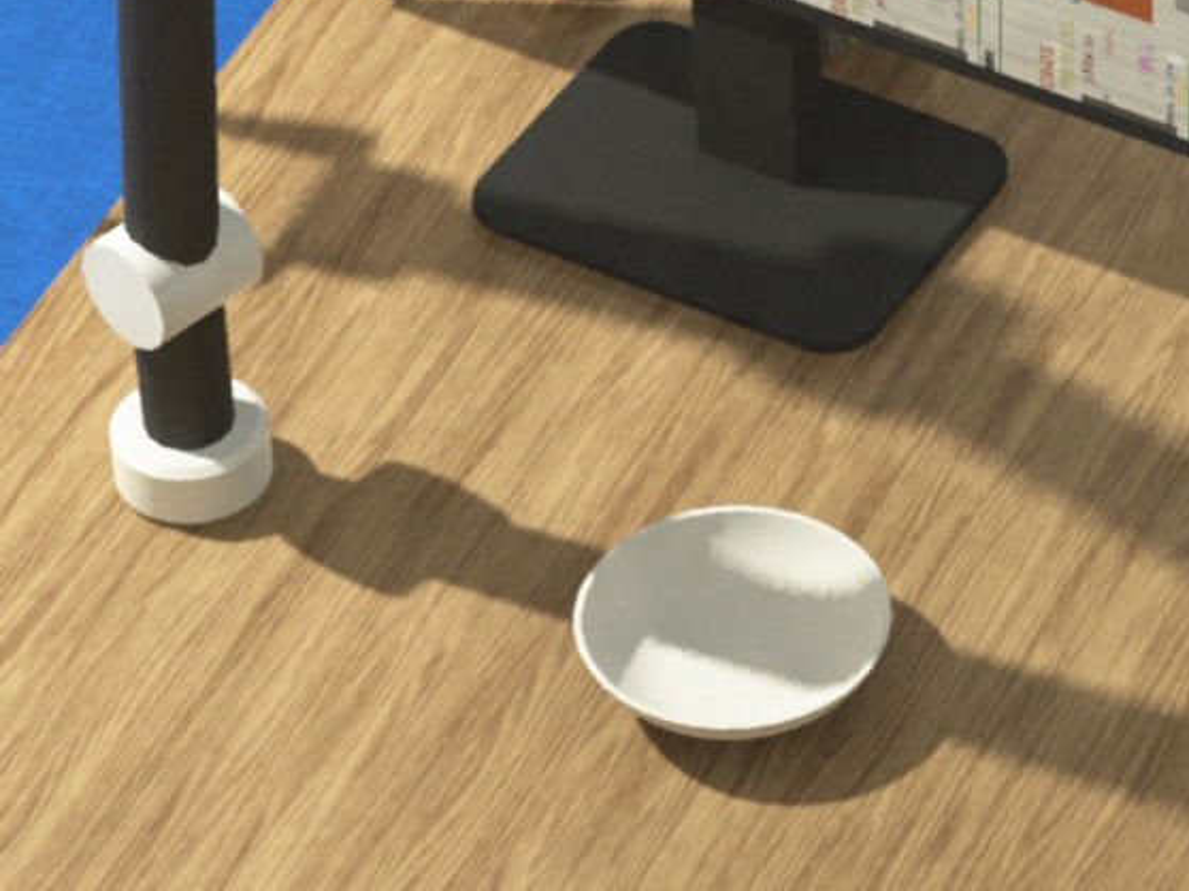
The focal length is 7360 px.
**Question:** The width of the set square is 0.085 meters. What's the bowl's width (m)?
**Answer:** Approximately 0.14 meters.

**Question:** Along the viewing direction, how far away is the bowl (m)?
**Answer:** Approximately 3.31 meters.

